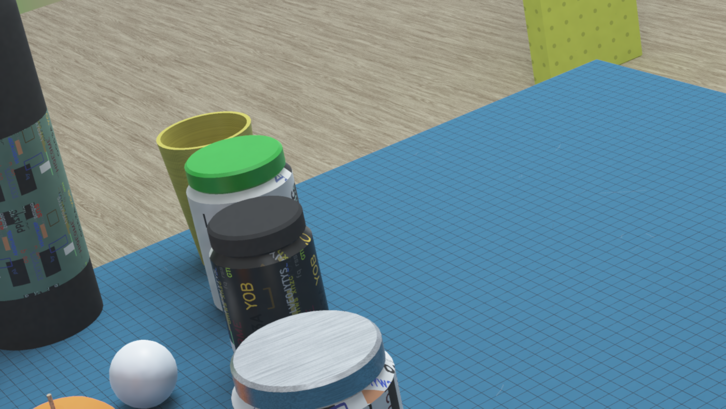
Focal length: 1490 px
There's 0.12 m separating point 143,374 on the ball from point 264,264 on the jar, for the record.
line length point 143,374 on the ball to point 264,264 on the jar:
0.12 m
